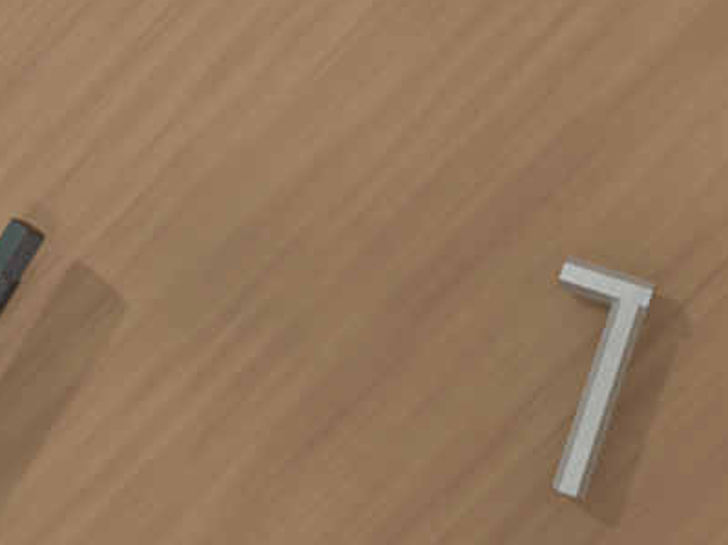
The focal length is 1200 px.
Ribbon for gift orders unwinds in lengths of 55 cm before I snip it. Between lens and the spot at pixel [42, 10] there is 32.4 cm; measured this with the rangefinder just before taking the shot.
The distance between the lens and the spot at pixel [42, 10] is 32.4 cm.
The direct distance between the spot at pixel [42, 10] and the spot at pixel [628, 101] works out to 15.7 cm.
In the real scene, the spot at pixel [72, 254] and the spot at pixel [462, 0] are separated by 12 cm, point to point.
